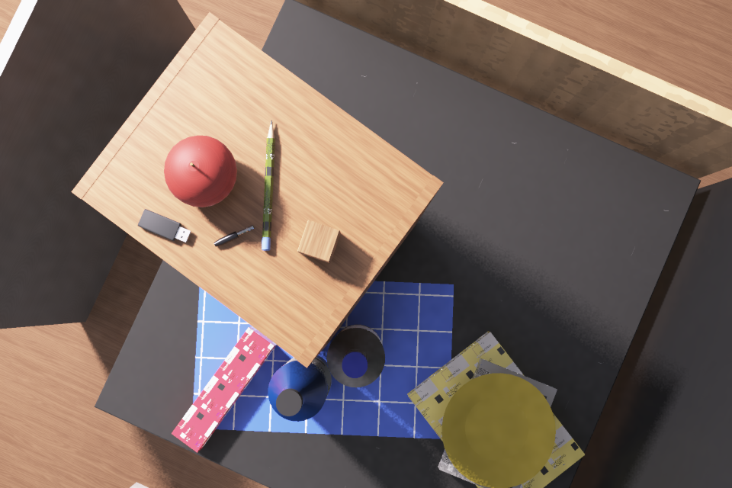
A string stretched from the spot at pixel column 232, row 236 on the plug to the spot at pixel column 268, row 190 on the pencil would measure 5.7 cm.
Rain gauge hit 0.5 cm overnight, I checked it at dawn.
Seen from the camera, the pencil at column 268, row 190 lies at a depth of 79.4 cm.
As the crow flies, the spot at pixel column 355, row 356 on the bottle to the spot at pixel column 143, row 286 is 116.1 cm.
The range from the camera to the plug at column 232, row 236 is 79.2 cm.
